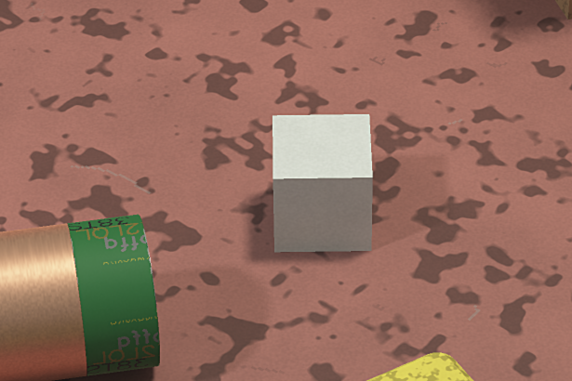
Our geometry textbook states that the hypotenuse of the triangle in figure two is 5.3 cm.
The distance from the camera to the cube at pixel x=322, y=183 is 56.9 cm.
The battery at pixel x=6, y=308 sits 52.9 cm from the camera.
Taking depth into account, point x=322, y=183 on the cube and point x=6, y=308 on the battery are 8.1 cm apart.
